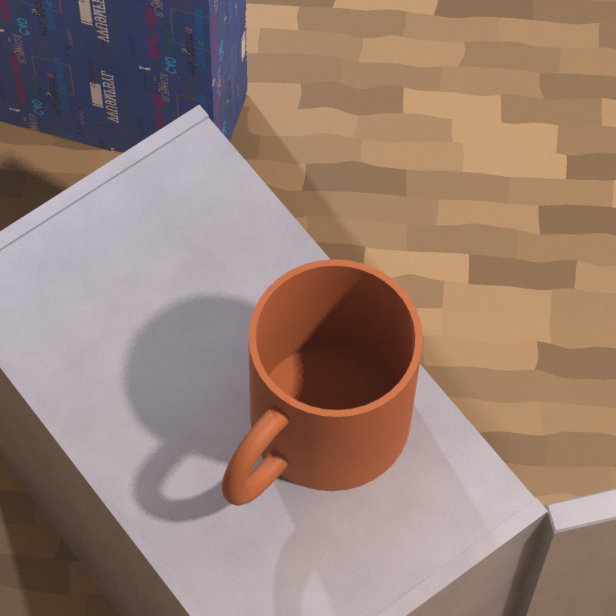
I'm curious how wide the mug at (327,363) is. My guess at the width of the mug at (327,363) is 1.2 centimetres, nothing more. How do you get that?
Distance ≈ 91.8 cm
Edge pixels: (249, 375), (412, 404)
Span in the image = √((412 − 249)² + (404 − 375)²) = 166 px
Focal length ≈ 2190 px
Real span = distance × span in the image ÷ focal length = 91.8 × 166 ÷ 2190 = 7.0 cm
